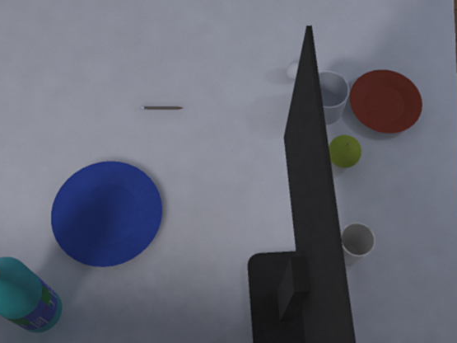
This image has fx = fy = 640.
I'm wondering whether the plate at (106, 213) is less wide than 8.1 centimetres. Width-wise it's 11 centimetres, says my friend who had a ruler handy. No
